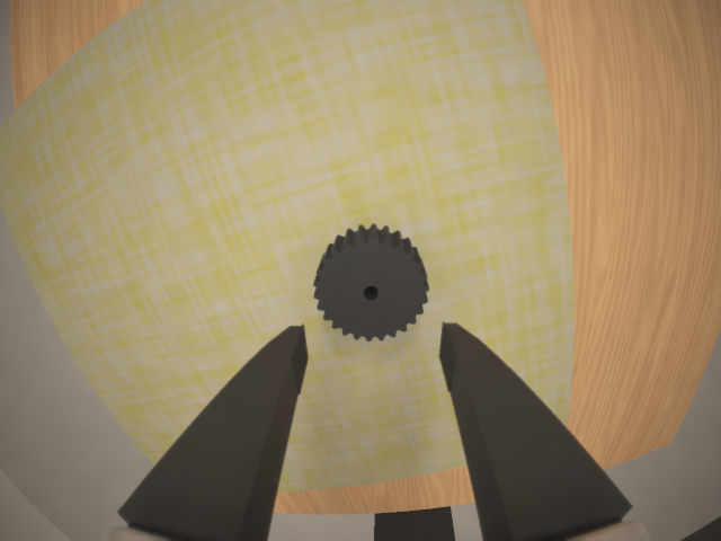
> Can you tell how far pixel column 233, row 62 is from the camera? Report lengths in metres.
0.143m from the camera.
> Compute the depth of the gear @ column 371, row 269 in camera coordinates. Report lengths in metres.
0.158m.
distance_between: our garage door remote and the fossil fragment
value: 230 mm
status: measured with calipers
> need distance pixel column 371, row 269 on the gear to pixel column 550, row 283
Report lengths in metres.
roughly 0.104m
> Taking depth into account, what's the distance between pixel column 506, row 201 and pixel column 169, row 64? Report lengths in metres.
Approximately 0.183m.
